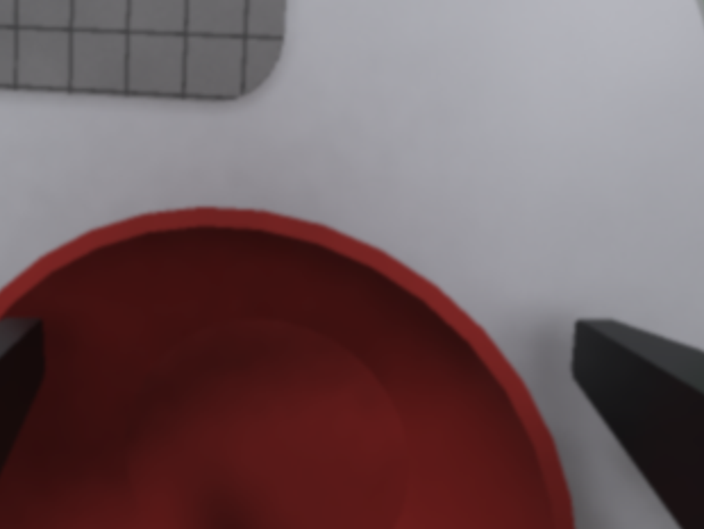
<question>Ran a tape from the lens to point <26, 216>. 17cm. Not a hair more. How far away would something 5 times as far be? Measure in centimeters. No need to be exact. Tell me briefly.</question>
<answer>It works out to 85cm.</answer>
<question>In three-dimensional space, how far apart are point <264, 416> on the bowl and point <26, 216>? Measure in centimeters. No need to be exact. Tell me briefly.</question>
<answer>It comes to 6cm.</answer>
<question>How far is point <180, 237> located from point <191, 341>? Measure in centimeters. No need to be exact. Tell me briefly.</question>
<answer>Straight line: 4cm.</answer>
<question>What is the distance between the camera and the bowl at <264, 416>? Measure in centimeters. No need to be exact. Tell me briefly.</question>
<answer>Depth: 17cm.</answer>
